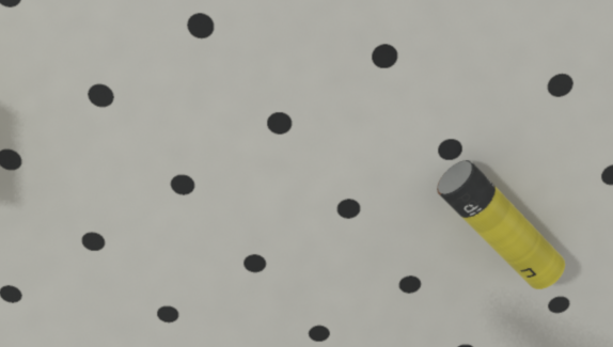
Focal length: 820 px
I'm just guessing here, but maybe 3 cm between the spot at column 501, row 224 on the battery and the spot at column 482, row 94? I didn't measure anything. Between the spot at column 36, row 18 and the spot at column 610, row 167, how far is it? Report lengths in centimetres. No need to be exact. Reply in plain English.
18 cm
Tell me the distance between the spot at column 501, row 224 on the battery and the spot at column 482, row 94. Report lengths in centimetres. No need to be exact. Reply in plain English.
It comes to 4 cm.
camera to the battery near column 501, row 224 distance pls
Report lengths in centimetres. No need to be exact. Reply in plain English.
That's 25 cm.
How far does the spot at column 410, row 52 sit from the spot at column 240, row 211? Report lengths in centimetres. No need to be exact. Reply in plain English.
About 8 cm, straight-line.
